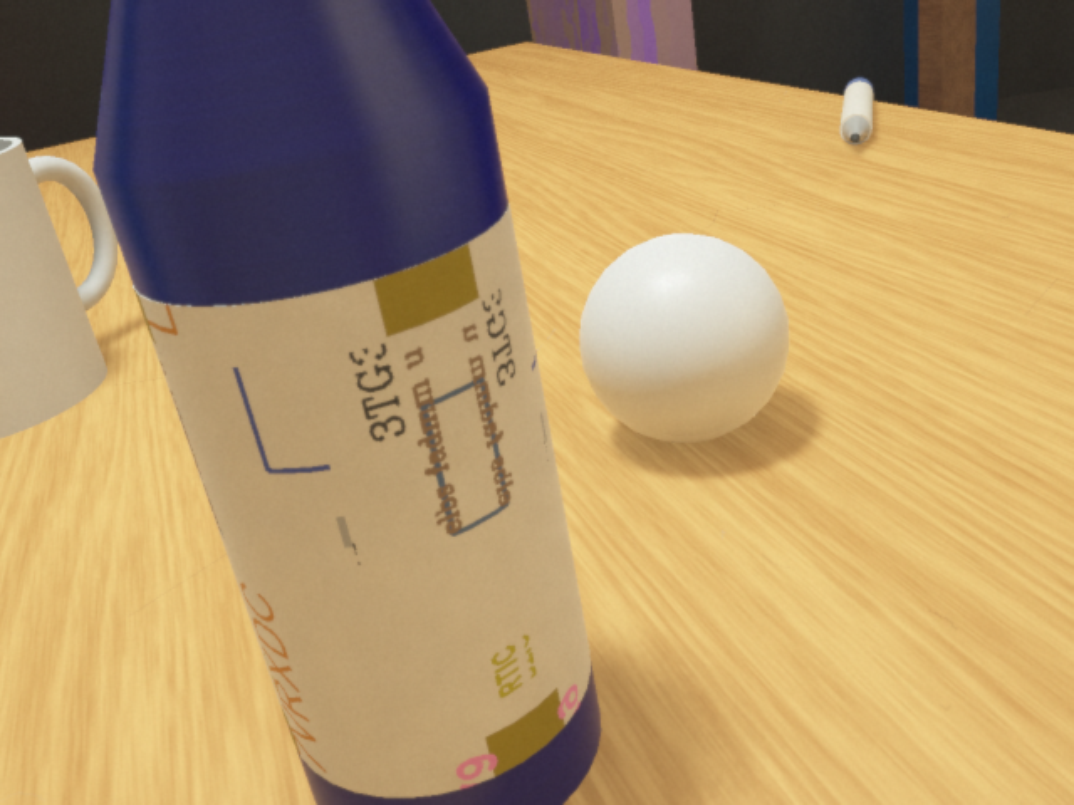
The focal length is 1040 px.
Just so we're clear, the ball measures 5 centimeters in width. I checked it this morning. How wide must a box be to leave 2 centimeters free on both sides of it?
9 centimeters
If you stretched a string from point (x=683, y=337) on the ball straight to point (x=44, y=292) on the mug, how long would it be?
about 23 centimeters
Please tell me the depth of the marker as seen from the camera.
about 50 centimeters
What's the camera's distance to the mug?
about 35 centimeters
